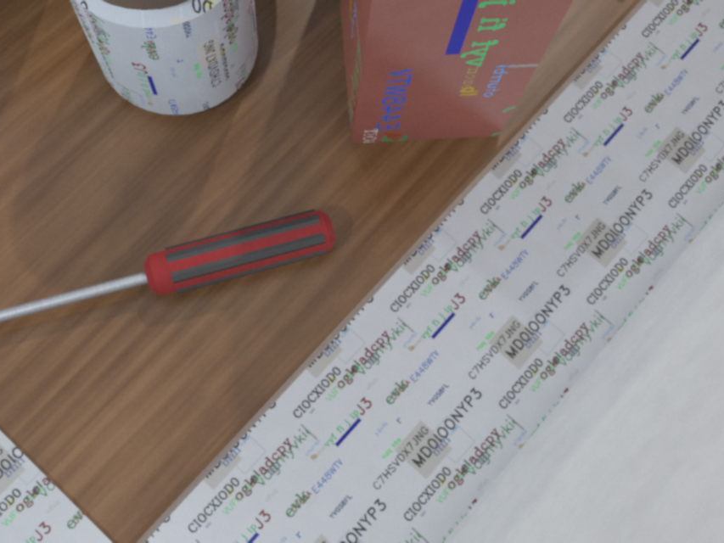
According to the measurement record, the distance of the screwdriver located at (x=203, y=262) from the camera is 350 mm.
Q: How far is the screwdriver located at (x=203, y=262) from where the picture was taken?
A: You said it's 350 mm.
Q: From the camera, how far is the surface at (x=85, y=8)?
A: The camera is 310 mm from the surface at (x=85, y=8).
